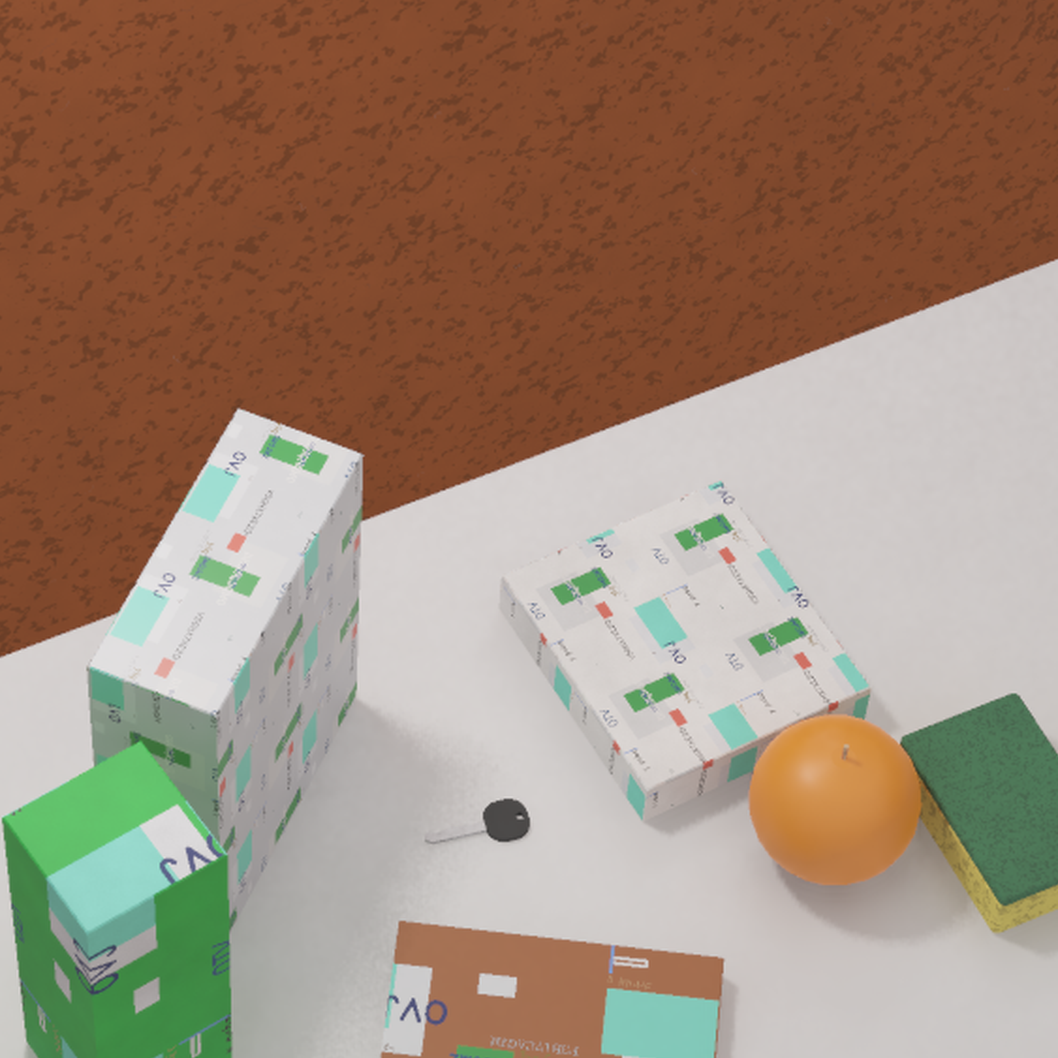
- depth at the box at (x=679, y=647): 1.97 metres
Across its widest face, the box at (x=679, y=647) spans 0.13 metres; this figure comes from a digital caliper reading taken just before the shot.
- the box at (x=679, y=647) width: 0.13 metres
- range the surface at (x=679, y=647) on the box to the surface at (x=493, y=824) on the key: 0.13 metres
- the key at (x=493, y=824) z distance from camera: 1.89 metres
